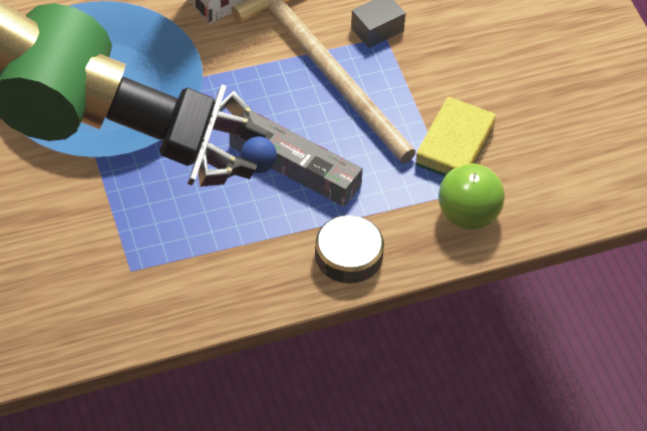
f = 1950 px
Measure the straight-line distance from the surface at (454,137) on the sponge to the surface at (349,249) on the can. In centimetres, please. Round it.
23 centimetres
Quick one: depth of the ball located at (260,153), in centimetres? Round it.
211 centimetres
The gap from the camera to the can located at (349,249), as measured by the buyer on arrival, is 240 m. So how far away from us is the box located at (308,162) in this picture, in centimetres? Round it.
247 centimetres
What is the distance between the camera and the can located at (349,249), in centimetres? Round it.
About 240 centimetres, going by the photo. Is 240 m a typo?
